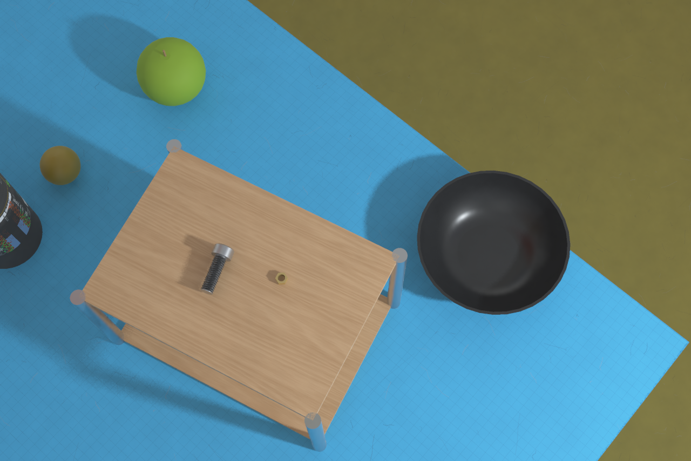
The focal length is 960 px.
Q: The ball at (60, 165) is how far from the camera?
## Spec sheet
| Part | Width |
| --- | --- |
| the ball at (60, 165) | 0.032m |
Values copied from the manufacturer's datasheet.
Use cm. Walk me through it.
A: Actual span ≈ 3.2 cm (given)
Edge pixels: (39, 165), (80, 165)
Apparent span = 80 - 39 = 41 px
Depth = focal length · actual span / apparent span = 960 · 3.2 / 41 = 74.9 cm
